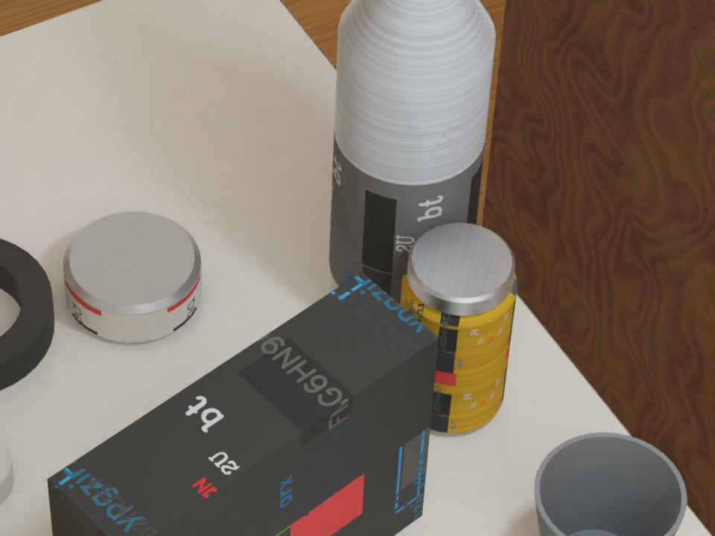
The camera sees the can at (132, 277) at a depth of 1.5 meters.
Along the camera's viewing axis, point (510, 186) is 2.1 meters out.
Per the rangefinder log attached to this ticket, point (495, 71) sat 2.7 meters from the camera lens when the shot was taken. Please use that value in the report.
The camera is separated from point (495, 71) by 2.7 meters.
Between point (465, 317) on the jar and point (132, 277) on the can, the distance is 0.2 meters.
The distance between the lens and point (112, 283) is 1.5 meters.
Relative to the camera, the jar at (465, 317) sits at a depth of 1.4 meters.
